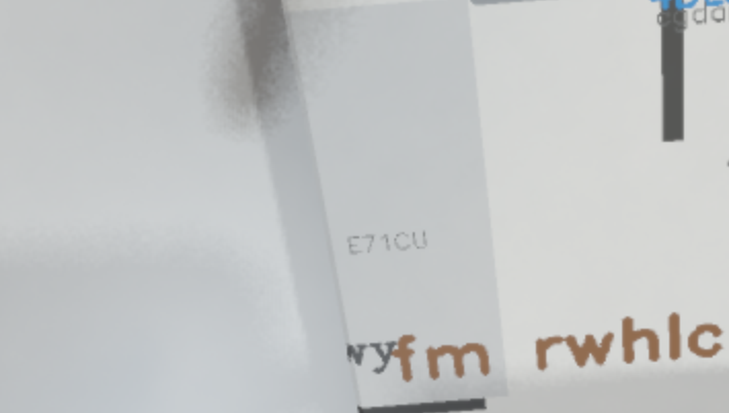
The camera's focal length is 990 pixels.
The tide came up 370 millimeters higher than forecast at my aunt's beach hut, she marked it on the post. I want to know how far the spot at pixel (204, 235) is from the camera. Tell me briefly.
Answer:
Estimated at 153 millimeters.
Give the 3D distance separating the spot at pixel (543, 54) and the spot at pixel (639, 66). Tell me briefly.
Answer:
Straight line: 11 millimeters.
